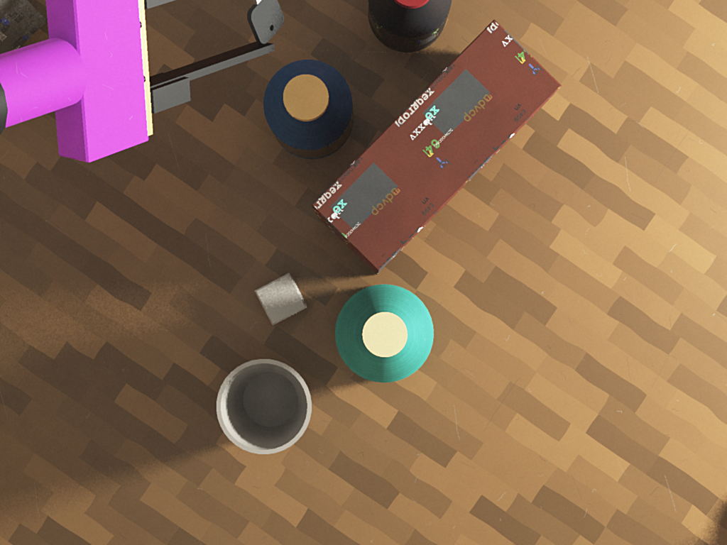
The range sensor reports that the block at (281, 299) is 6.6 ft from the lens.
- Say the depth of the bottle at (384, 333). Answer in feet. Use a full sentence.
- The z-distance from the camera to the bottle at (384, 333) is 6.1 ft.
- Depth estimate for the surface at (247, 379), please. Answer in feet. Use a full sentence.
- The range from the camera to the surface at (247, 379) is 6.6 ft.
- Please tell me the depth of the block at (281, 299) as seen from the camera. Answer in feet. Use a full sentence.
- In camera coordinates, the block at (281, 299) has a depth of 6.6 ft.
